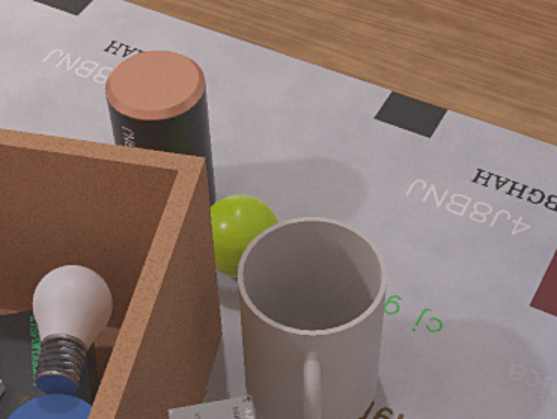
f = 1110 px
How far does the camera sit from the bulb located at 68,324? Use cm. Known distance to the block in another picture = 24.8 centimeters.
62.3

